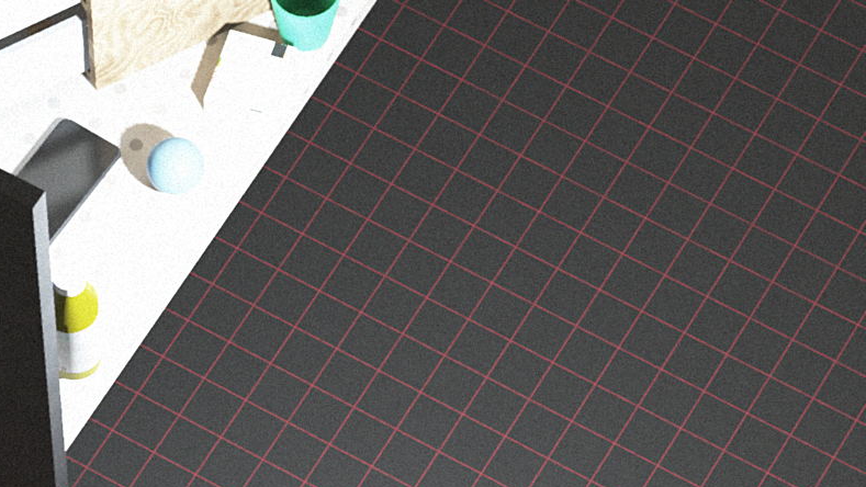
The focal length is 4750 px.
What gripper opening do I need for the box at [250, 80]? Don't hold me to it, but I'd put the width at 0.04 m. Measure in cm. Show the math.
Depth ≈ 461.7 cm
Edge pixels: (216, 67), (284, 93)
Span in pixels = √((284 − 216)² + (93 − 67)²) = 73 px
True span = depth × span in pixels ÷ focal length = 461.7 × 73 ÷ 4750 = 7.1 cm
